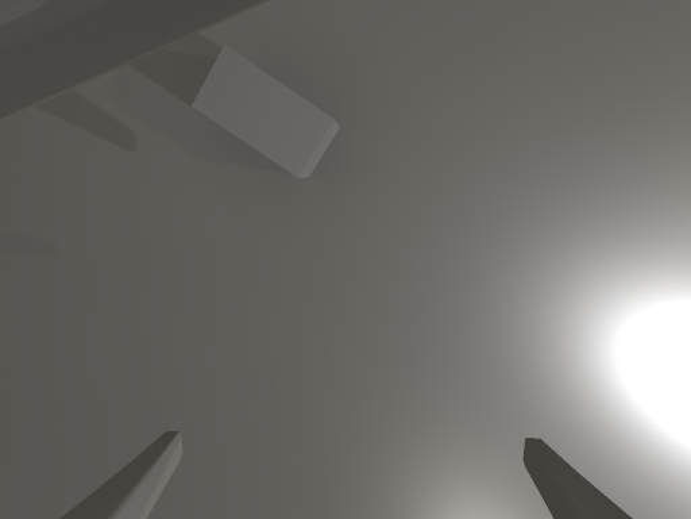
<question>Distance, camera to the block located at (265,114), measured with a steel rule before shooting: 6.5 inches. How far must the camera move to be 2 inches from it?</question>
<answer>4.5 inches</answer>
